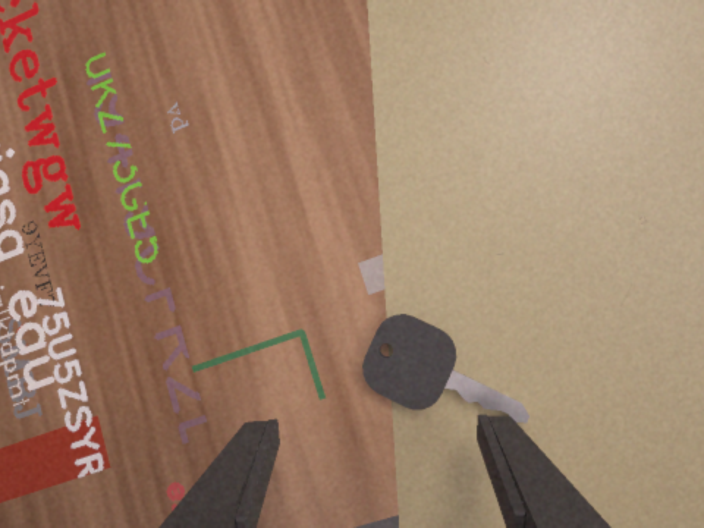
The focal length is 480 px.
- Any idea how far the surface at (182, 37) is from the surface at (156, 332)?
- approximately 95 millimetres
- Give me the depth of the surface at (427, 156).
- approximately 137 millimetres
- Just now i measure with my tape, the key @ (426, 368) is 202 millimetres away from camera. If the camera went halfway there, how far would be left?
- 101 millimetres
